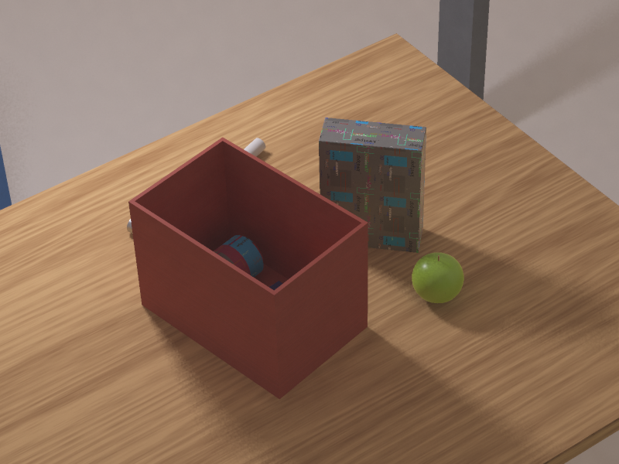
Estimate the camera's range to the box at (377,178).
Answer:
~8.5 feet
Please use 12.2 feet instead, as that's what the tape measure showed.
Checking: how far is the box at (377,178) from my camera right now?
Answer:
12.2 feet
